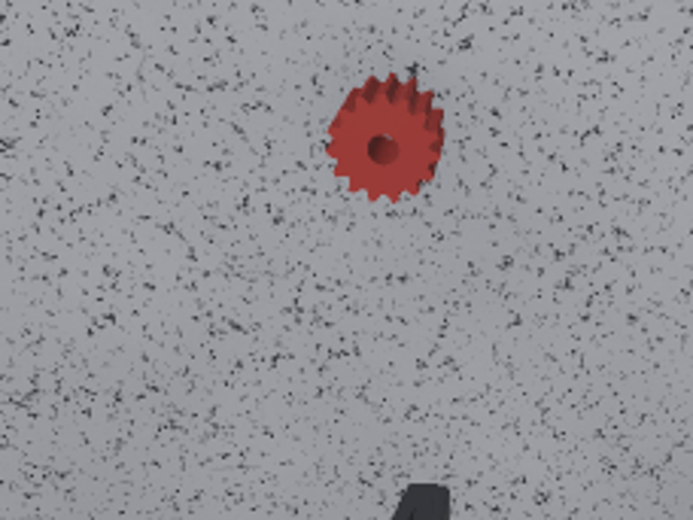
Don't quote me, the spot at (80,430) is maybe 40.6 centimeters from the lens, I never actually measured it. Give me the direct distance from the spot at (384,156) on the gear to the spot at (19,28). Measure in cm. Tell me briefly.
Looks like 7.9 centimeters.
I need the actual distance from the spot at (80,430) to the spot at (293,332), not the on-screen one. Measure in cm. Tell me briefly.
Roughly 5.9 centimeters.
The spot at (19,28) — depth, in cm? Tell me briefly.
It's roughly 22.5 centimeters from the lens.
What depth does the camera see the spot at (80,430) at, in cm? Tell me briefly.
Somewhere near 26.3 centimeters.
